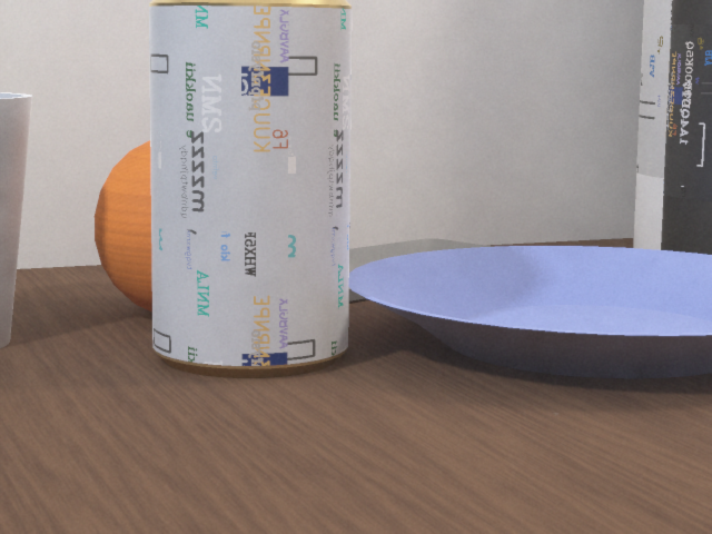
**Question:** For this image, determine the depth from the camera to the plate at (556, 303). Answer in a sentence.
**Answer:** That's 563 mm.

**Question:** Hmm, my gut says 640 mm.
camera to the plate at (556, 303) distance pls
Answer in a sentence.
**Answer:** The camera is 563 mm from the plate at (556, 303).

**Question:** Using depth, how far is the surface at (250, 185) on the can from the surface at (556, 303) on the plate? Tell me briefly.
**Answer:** roughly 172 mm

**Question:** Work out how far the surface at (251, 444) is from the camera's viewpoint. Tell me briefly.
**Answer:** Looks like 380 mm.

